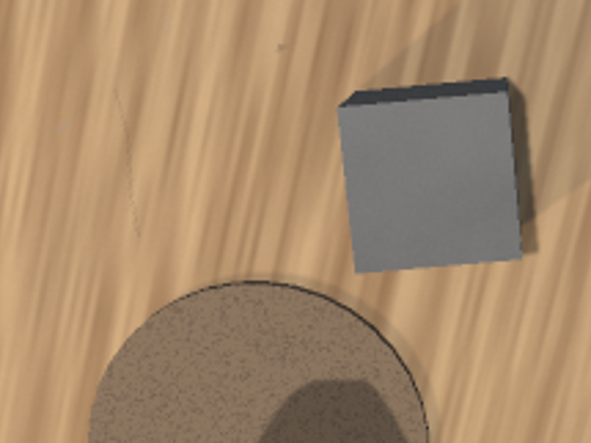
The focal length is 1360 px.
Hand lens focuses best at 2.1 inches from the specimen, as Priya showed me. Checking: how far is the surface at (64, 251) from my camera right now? The camera is 14.5 inches from the surface at (64, 251).
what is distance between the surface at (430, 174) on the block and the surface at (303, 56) Estimated: 2.3 inches.
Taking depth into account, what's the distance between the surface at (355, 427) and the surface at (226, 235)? It's about 2.4 inches.
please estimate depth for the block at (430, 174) Depth: 12.2 inches.
